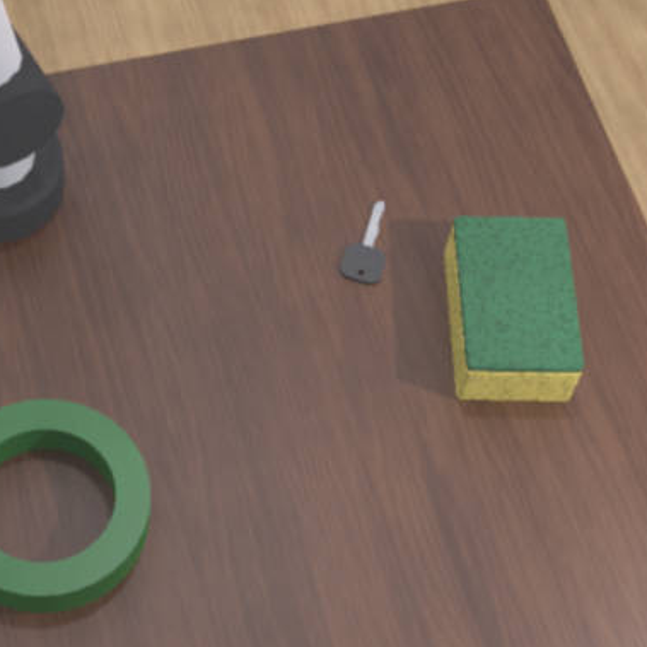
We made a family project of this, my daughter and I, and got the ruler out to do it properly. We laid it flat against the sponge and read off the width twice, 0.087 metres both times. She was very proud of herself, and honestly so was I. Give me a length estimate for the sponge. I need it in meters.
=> It's 0.133 metres long.
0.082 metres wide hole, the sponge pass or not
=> No
